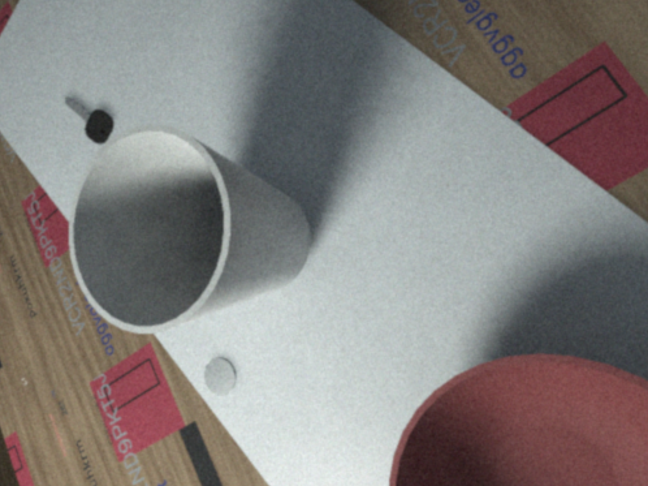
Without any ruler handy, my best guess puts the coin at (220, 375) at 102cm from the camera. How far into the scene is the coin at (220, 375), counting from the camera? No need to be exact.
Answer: 31cm, roughly.
